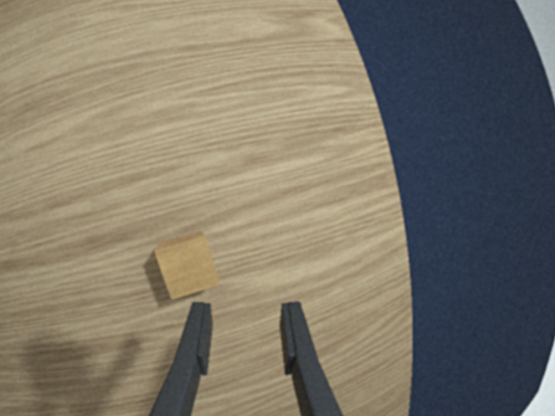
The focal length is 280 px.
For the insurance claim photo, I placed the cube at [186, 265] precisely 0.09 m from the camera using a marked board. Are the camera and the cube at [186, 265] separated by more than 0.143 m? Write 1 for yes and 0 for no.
0
